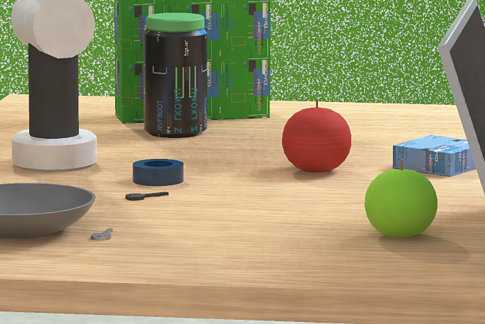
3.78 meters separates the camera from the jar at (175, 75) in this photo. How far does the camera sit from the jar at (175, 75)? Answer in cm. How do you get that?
Depth = 378.0 cm (from the question)
Answer: 378.0 cm
